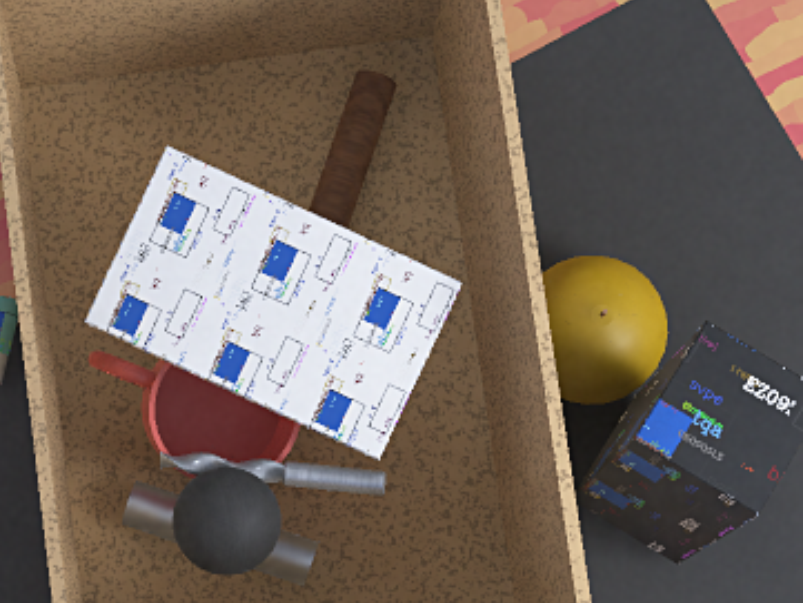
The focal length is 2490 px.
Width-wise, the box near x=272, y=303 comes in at 0.1 metres.
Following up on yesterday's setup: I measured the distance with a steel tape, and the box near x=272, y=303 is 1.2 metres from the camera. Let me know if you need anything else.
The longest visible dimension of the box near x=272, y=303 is 0.16 metres.
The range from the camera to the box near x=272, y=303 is 1.2 metres.
